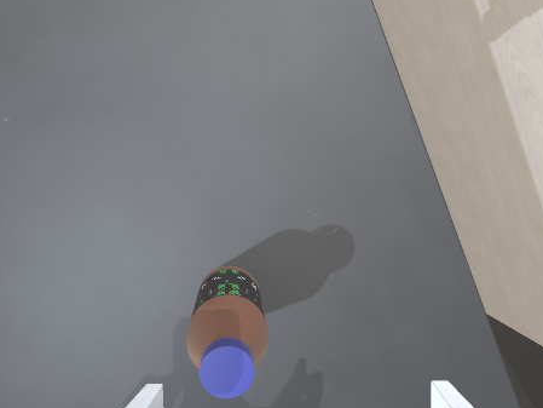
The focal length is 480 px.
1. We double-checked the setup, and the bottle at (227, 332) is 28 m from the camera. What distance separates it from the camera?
I think there's been a mix-up: it looks like 28 centimetres, not 28 m.
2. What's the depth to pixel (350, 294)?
42.4 centimetres.
